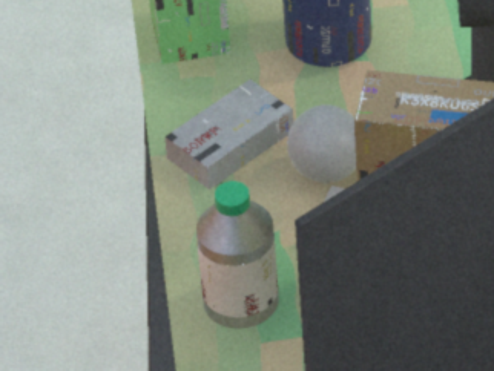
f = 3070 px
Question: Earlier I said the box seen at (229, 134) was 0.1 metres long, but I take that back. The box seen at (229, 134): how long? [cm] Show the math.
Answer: Depth ≈ 284.1 cm
Edges: (179, 168), (280, 100)
Span in pixels = √((280 − 179)² + (168 − 100)²) = 122 px
Physical span = depth × span in pixels / focal length = 284.1 × 122 / 3070 = 11.3 cm
